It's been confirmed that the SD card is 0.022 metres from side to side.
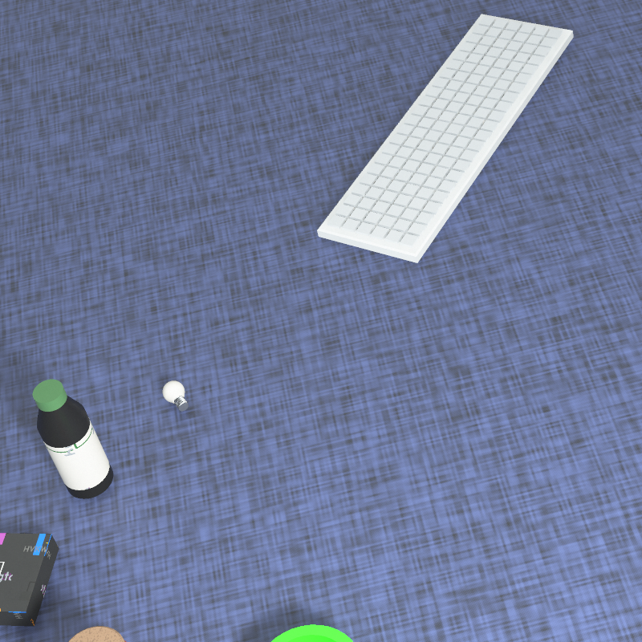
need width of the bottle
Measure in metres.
Something like 0.05 metres.
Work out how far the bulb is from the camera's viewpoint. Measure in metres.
Its depth is about 1.57 metres.
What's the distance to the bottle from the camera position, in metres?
About 1.46 metres.
